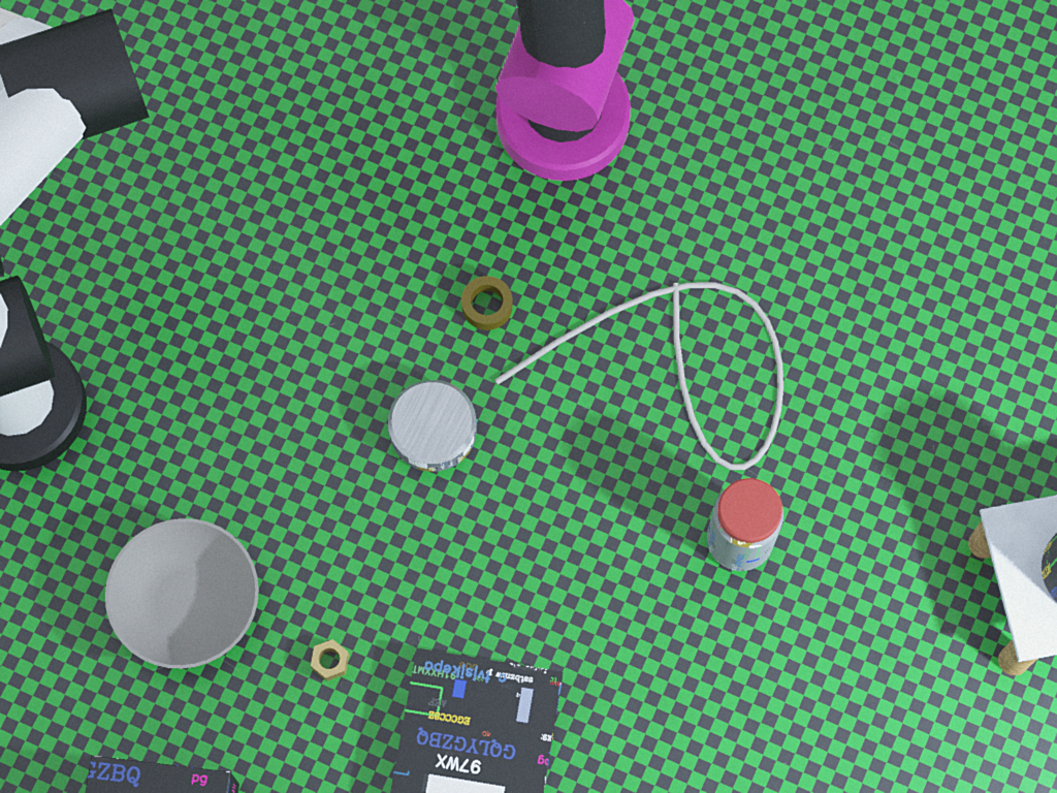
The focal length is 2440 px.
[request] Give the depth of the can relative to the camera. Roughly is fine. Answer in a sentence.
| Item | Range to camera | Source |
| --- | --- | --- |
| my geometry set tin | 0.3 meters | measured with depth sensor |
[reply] Its depth is about 2.4 meters.
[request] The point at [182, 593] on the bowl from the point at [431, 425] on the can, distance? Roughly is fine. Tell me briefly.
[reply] Roughly 0.3 meters in a straight line.
